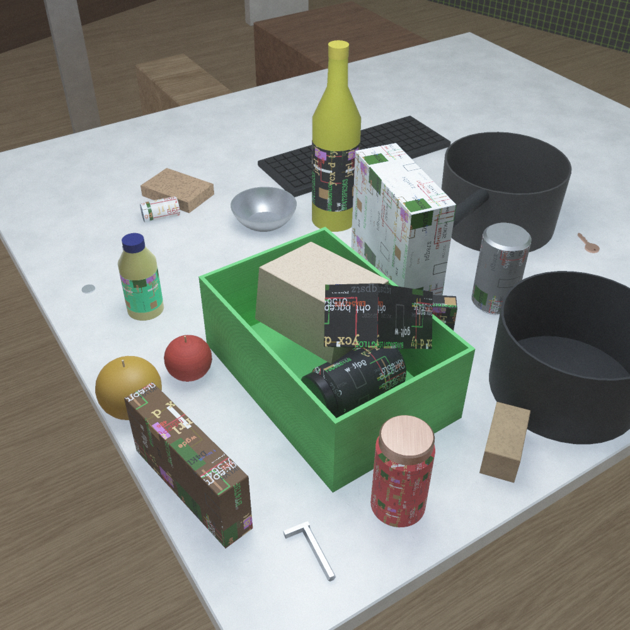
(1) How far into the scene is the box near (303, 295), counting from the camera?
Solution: 90.3 cm
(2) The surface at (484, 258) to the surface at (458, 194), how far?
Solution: 17.6 cm
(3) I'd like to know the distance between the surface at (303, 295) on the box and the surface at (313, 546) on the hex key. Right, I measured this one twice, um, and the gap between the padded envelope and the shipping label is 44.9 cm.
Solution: 28.9 cm
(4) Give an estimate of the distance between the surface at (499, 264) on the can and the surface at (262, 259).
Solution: 32.6 cm
